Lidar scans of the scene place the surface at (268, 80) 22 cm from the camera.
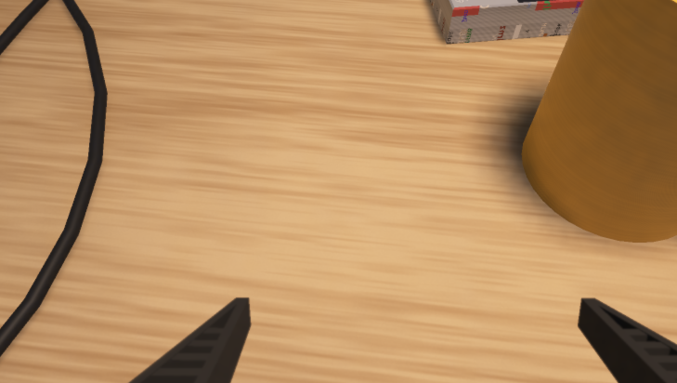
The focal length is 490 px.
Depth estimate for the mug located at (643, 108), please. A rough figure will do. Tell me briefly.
The camera is 13 cm from the mug located at (643, 108).
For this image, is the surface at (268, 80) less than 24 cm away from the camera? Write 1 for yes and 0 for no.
1
